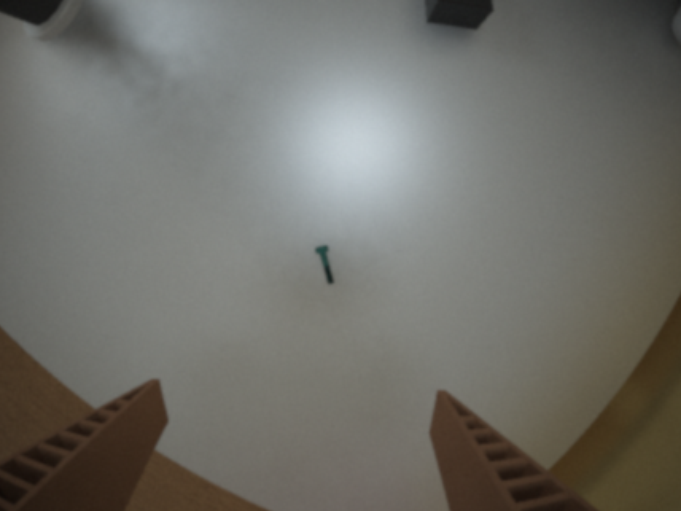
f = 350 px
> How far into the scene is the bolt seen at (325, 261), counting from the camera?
about 296 millimetres
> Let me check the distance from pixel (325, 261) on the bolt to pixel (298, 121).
about 122 millimetres
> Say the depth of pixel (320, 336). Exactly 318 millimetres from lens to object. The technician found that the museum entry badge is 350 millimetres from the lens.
318 millimetres
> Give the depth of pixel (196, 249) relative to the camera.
about 304 millimetres
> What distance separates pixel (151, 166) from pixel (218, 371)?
about 212 millimetres
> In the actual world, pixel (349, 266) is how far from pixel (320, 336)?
about 71 millimetres
